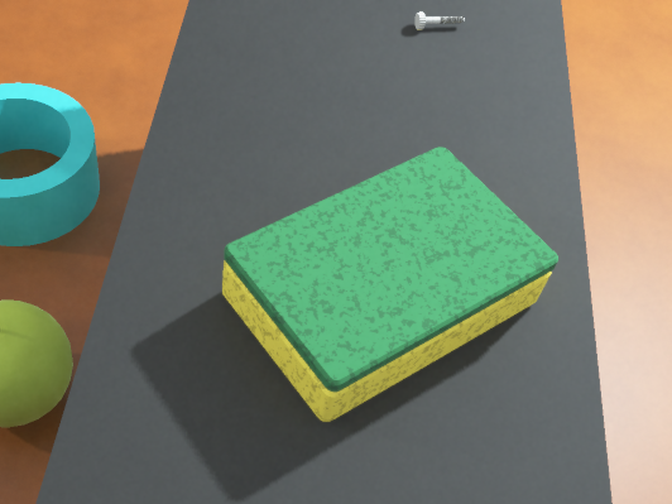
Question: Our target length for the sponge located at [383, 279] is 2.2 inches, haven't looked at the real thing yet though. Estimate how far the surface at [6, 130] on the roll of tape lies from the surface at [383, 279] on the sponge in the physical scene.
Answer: Straight line: 17.1 inches.

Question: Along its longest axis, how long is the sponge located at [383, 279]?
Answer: close to 3.7 inches

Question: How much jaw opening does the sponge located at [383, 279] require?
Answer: Just about 2.5 inches.

